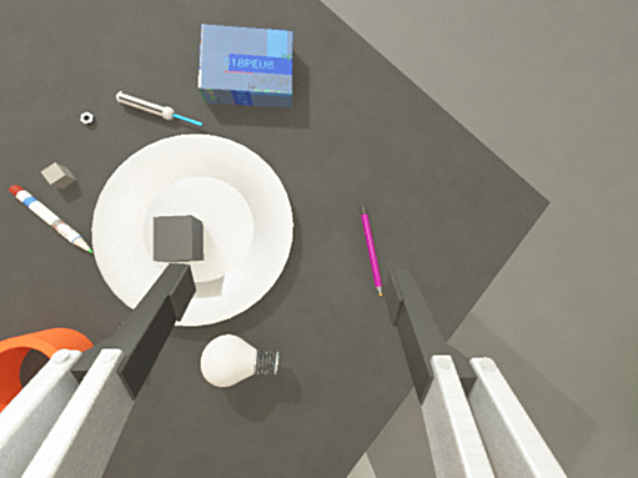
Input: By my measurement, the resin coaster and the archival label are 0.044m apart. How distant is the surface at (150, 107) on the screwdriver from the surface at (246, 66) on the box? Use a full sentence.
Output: Going straight from the surface at (246, 66) on the box to the surface at (150, 107) on the screwdriver covers 0.133m.
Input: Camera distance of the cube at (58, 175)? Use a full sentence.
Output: The cube at (58, 175) has a depth from the camera of 0.346m.
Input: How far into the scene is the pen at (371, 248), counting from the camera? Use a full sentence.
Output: The z-distance from the camera to the pen at (371, 248) is 0.384m.
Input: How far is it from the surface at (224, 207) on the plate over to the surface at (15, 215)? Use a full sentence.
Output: Taking depth into account, the surface at (224, 207) on the plate and the surface at (15, 215) are 0.247m apart.
